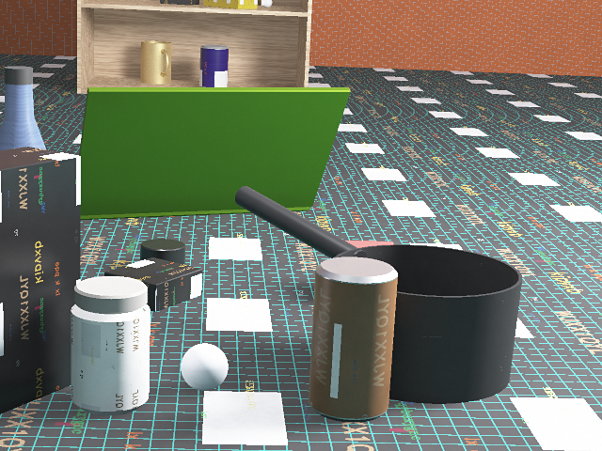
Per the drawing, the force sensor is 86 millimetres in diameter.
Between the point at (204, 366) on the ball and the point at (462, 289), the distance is 284 millimetres.
